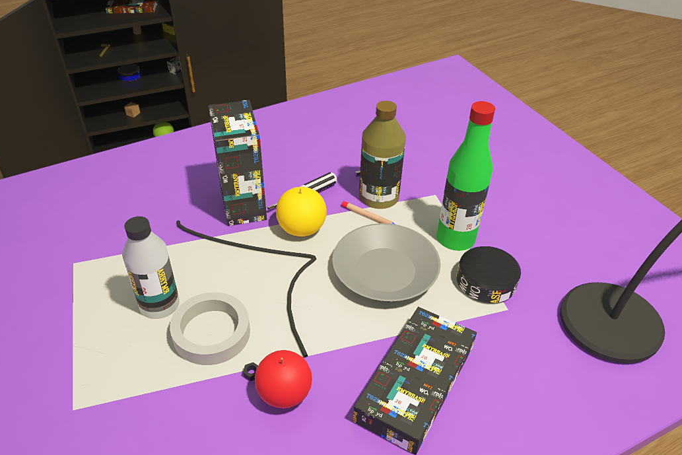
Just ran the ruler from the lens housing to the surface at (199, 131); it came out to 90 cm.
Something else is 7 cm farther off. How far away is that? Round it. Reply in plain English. That comes to 97 cm.
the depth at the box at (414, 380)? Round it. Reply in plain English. Depth: 57 cm.
